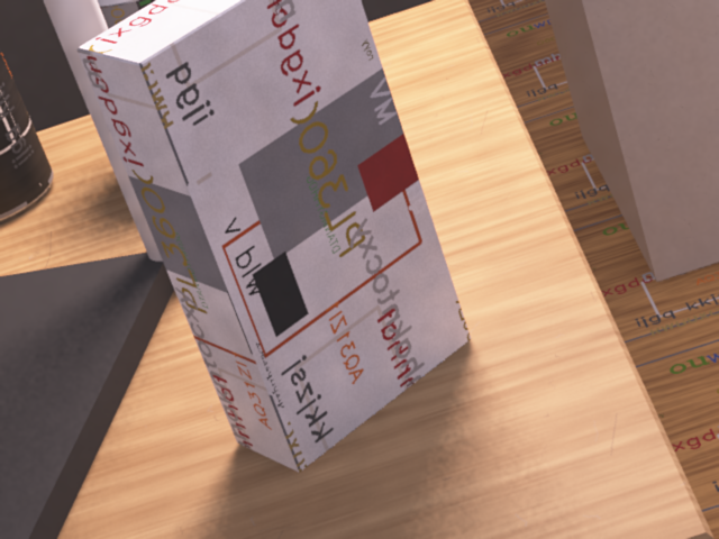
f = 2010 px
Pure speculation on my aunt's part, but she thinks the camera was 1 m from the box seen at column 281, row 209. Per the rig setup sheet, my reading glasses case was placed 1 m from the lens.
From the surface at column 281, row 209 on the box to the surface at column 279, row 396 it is 0.072 m.
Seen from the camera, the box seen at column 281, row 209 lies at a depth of 0.735 m.
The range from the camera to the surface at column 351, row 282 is 0.765 m.
